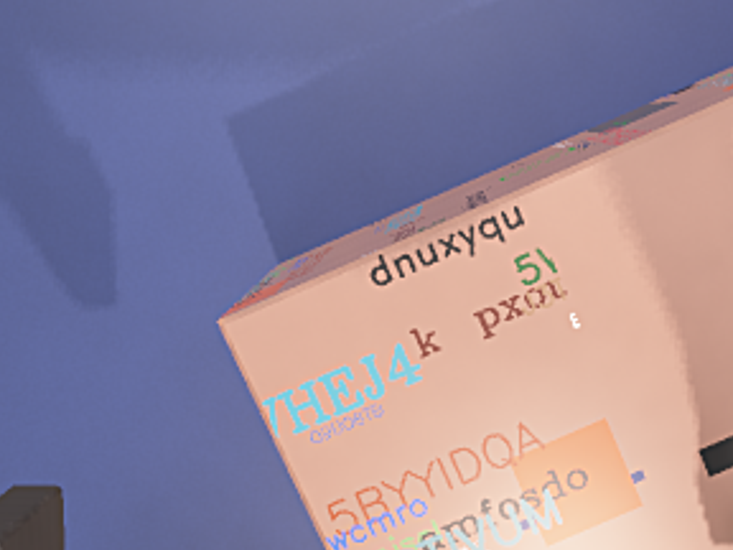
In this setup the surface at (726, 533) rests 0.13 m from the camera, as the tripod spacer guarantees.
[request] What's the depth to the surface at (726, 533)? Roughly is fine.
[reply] 0.13 m
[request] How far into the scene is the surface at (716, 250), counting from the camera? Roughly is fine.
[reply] 0.12 m
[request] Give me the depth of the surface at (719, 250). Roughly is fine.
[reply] 0.12 m
